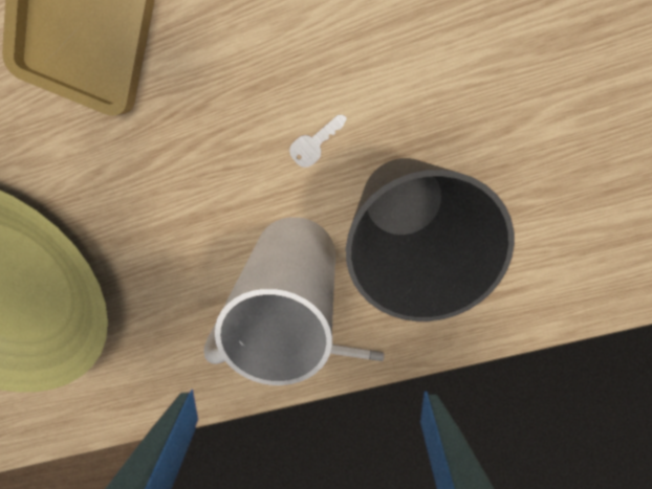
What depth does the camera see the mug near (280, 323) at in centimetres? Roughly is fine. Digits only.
28
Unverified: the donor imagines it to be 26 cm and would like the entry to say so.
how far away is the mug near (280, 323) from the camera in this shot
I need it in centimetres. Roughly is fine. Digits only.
28
